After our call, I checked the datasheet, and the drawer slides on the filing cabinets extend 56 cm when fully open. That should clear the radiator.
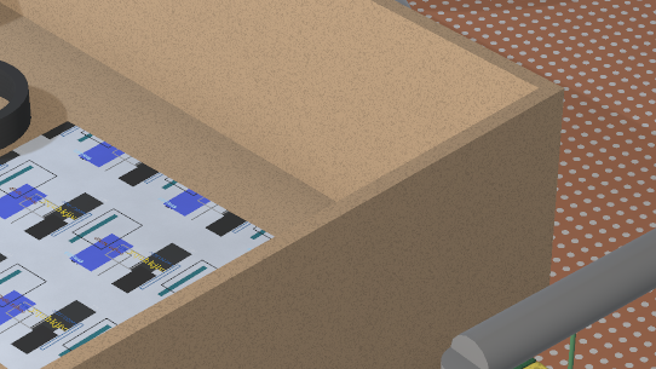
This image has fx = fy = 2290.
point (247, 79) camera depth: 155 cm
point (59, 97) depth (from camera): 163 cm
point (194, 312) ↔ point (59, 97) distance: 49 cm
